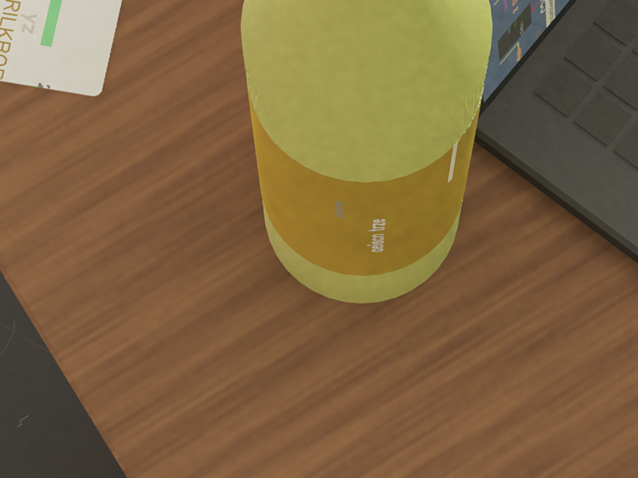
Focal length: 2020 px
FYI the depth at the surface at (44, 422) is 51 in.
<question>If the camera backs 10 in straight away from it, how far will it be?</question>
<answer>61 in</answer>
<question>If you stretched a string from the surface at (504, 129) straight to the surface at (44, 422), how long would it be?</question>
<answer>28.7 in</answer>
